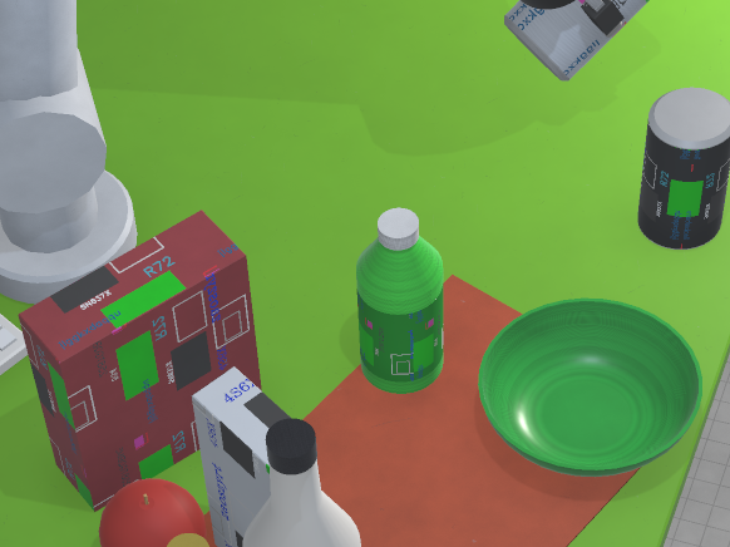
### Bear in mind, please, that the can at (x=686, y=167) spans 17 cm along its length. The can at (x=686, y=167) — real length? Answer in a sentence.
The overall length of the can at (x=686, y=167) works out to 17 cm.

